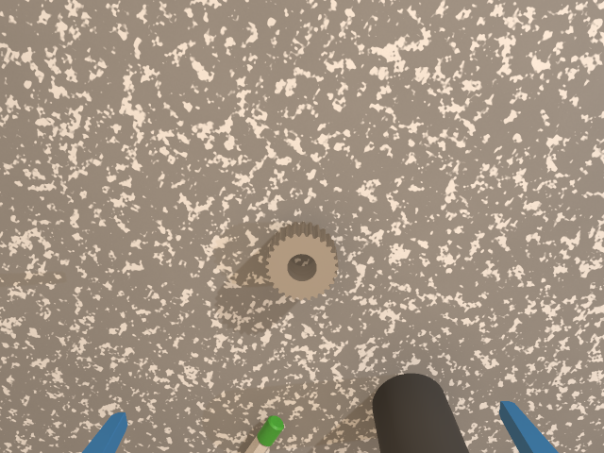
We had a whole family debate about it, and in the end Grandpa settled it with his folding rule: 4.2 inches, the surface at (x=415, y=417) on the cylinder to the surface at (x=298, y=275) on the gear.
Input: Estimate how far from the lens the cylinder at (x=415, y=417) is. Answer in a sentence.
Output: The cylinder at (x=415, y=417) sits 10.8 inches from the camera.
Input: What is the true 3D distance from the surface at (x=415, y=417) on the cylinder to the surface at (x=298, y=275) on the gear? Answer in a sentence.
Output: The direct distance between the surface at (x=415, y=417) on the cylinder and the surface at (x=298, y=275) on the gear works out to 4.2 inches.
